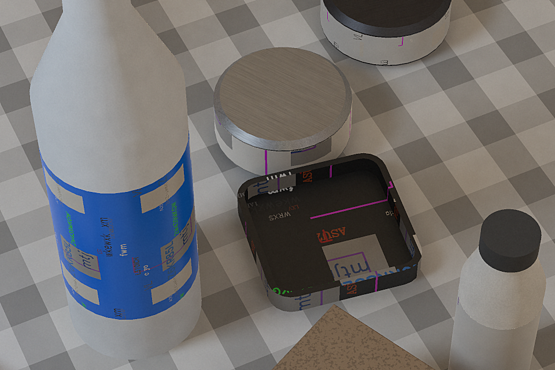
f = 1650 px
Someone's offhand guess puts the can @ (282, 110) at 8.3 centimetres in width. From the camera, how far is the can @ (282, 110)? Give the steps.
True size ≈ 8.5 cm
Edges: (214, 123), (351, 91)
Size in pixels = √((351 - 214)² + (123 - 91)²) = 141 px
Distance from the camera = focal length × true size / size in pixels = 1650 × 8.5 / 141 = 99.5 cm
